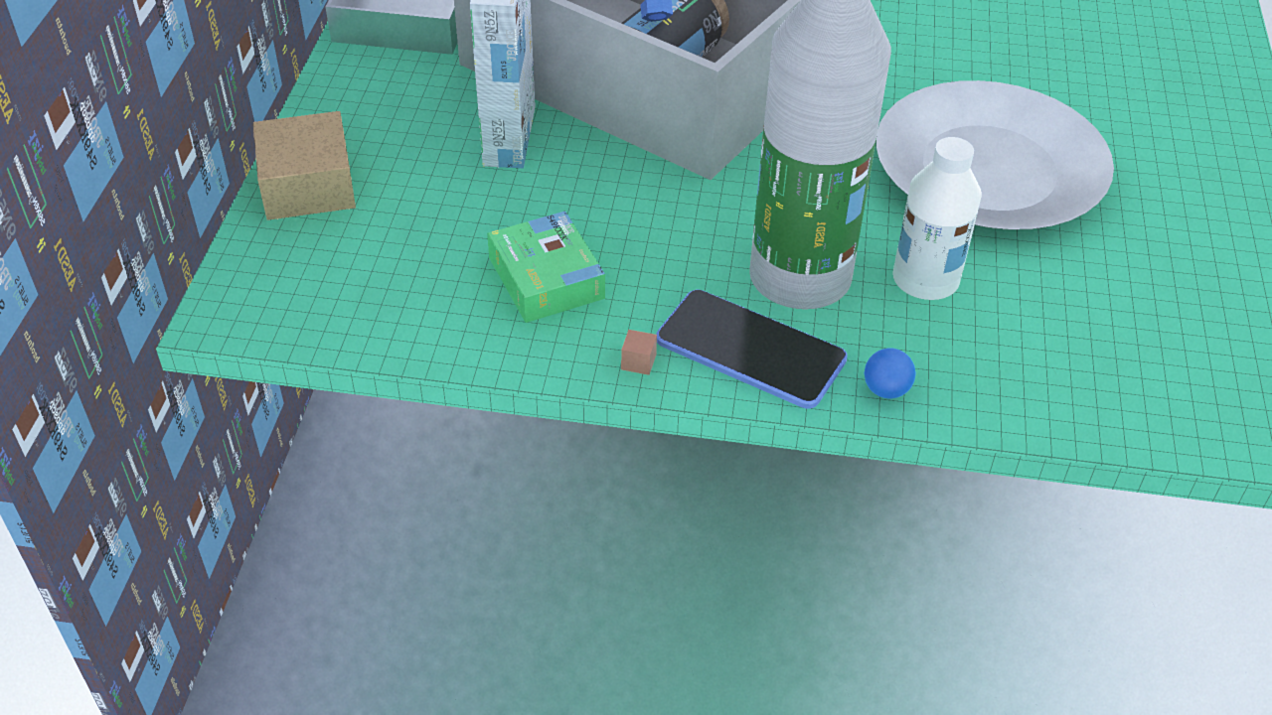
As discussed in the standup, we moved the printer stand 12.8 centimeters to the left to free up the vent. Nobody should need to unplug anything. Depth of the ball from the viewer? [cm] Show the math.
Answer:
Actual size ≈ 3.8 cm
Opposite edges: (865, 372), (914, 372)
Apparent size = 914 - 865 = 49 px
Focal length ≈ 1440 px
Distance from the camera = focal length · actual size / apparent size = 1440 · 3.8 / 49 = 111.7 cm
